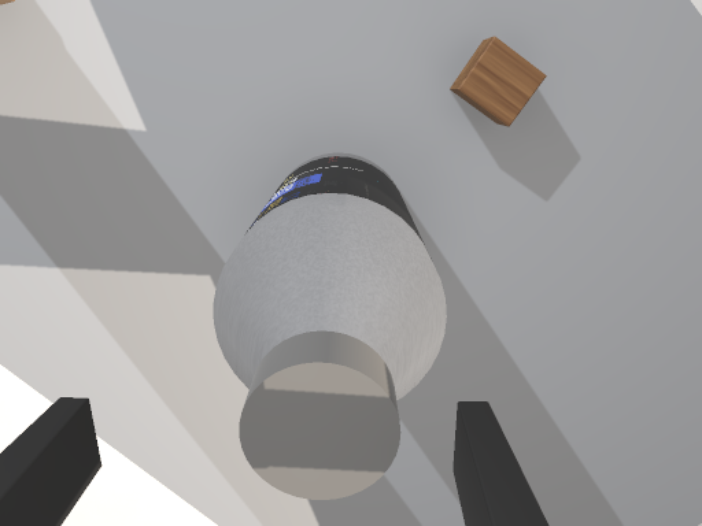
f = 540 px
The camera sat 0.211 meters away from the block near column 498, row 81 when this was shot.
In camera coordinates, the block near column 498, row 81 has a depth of 0.211 meters.
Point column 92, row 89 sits 0.231 meters from the camera.
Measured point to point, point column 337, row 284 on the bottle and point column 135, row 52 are 0.17 meters apart.
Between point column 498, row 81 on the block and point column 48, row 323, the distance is 0.237 meters.
